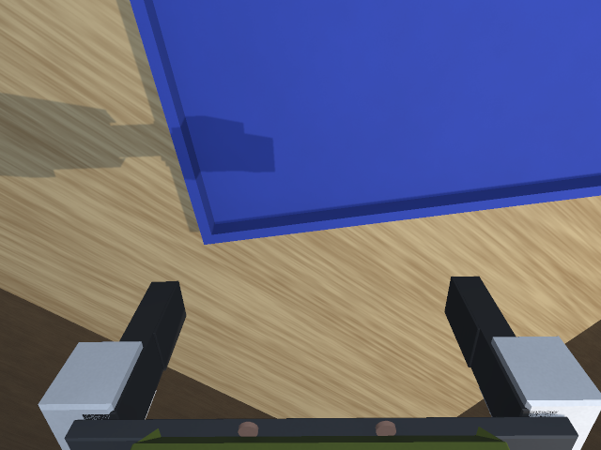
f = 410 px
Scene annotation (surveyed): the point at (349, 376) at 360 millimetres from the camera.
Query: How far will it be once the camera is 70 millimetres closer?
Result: 290 millimetres
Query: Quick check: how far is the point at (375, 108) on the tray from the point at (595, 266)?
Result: about 211 millimetres
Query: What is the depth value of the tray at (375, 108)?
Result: about 242 millimetres
